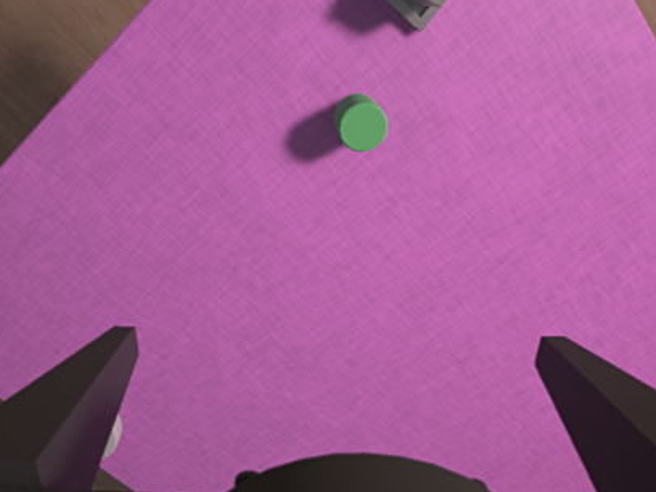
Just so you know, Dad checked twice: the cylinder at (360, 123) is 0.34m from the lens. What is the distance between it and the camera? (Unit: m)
0.34m
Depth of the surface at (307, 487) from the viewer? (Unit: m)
0.06m
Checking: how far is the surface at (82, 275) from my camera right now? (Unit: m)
0.41m
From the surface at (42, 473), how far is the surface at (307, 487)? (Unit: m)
0.04m
